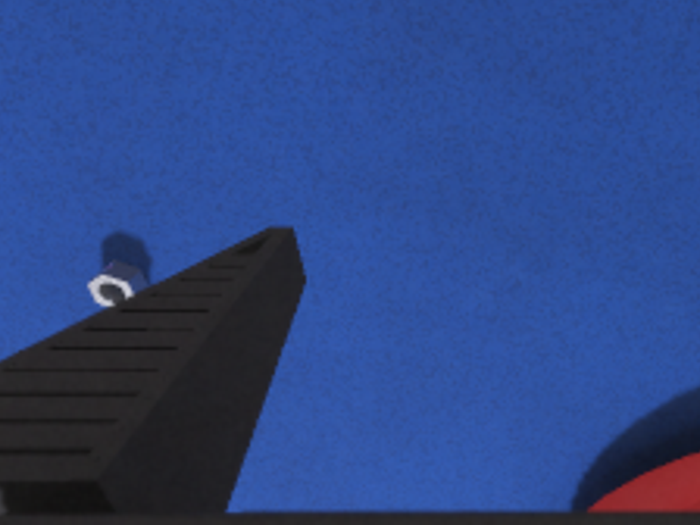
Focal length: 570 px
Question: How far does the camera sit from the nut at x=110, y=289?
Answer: ~0.271 m

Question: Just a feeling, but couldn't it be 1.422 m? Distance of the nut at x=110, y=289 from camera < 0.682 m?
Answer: yes

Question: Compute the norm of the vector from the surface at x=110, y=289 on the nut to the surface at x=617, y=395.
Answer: ~0.215 m

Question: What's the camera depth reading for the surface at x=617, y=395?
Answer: ~0.248 m

